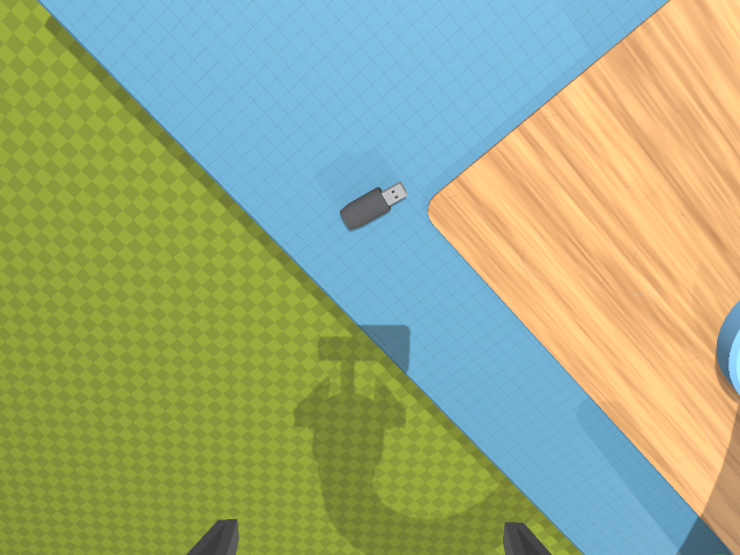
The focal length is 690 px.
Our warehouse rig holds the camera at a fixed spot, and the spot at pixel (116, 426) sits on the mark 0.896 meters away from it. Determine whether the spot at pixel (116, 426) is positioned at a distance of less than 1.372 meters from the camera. Yes.
